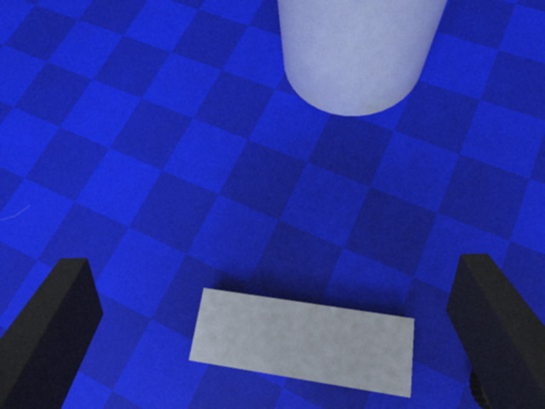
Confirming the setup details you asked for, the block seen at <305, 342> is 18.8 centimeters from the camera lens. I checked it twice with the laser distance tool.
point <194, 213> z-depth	23 centimeters.
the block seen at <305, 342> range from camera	18.8 centimeters.
